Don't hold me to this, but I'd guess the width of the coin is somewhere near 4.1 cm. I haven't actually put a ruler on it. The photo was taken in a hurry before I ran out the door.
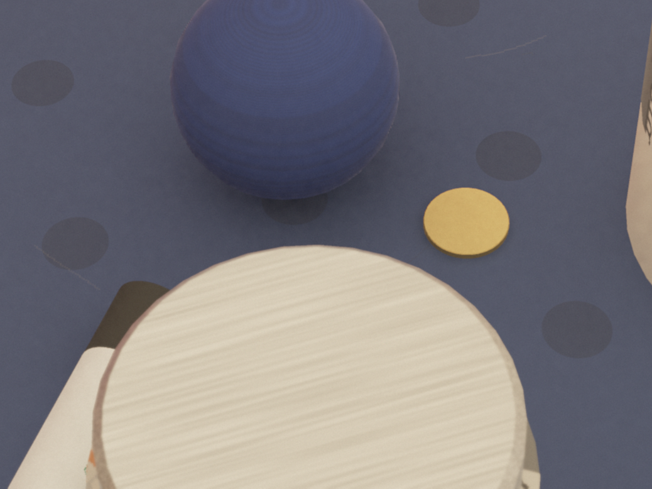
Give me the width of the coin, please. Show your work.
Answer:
Distance from the camera ≈ 49.6 cm
Endpoints: (423, 223), (509, 223)
Span in pixels = 509 − 423 = 86 px
Focal length ≈ 1990 px
Actual span = distance from the camera × span in pixels / focal length = 49.6 × 86 / 1990 = 2.1 cm
